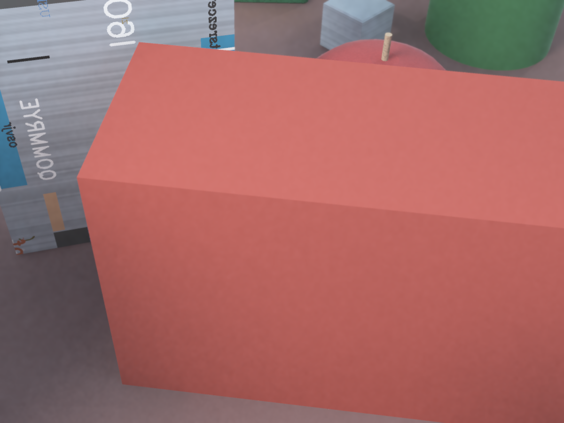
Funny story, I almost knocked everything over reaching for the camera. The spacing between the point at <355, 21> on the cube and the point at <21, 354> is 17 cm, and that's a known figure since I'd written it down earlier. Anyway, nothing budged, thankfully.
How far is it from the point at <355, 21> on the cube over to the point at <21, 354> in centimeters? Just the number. 17
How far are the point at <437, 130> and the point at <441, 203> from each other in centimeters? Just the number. 2.2
